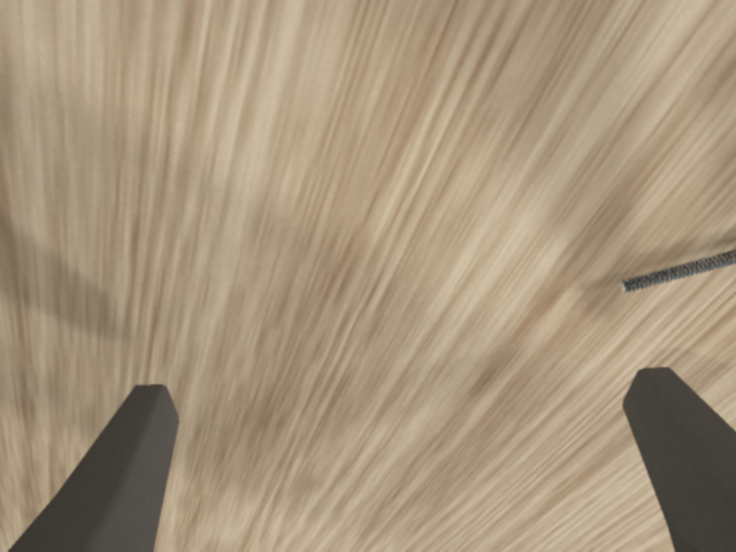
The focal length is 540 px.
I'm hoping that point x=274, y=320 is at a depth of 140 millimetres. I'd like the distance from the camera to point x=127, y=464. Approximately 95 millimetres.
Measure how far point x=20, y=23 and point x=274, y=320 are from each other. Approximately 68 millimetres.
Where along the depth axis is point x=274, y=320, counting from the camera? Approximately 118 millimetres.
